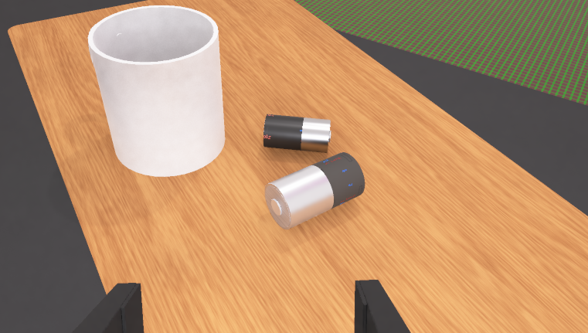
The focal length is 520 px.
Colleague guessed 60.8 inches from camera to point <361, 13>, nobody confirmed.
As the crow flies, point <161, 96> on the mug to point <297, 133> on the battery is 4.2 inches.
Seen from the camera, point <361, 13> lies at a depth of 89.1 inches.
